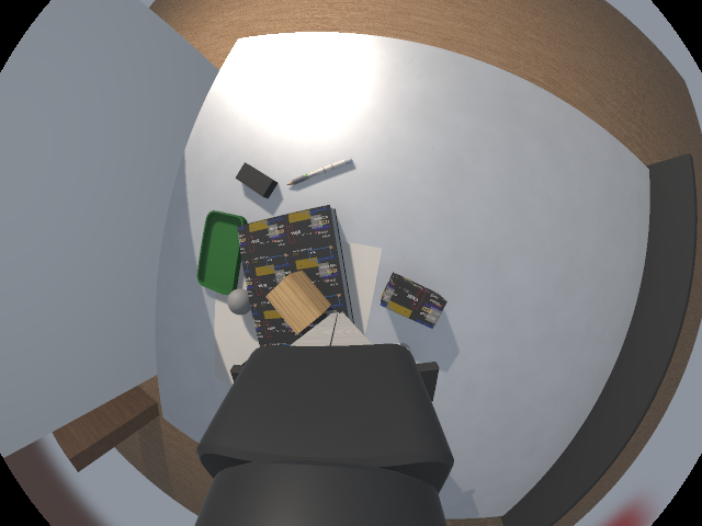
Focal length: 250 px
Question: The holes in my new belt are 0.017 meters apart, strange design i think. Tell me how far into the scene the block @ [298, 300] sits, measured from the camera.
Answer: 0.291 meters

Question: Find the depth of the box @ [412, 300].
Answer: 0.297 meters

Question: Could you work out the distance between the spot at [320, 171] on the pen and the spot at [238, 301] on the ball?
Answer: 0.234 meters

